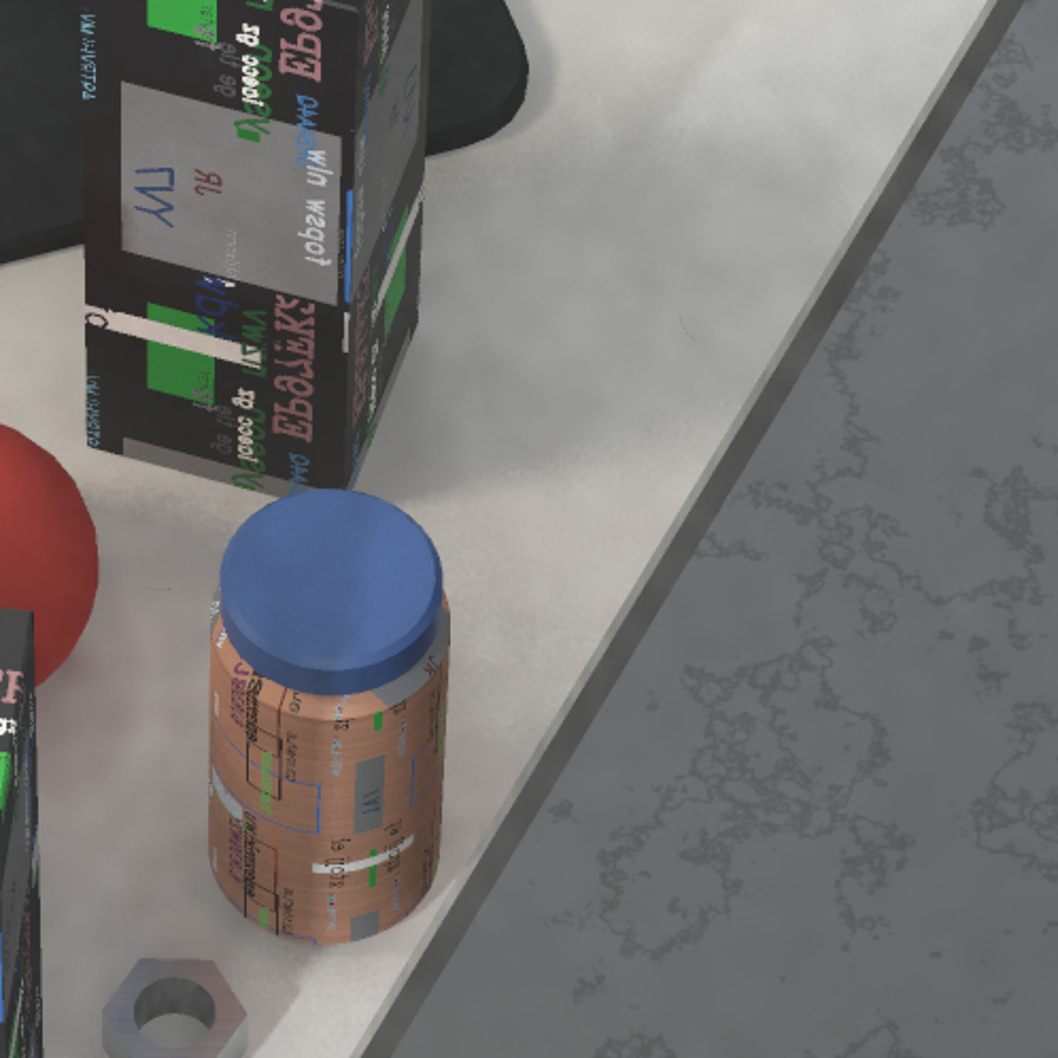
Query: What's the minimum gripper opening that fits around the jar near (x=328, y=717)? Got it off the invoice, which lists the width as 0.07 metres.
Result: 0.07 metres
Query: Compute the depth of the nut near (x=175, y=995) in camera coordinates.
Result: 2.52 metres
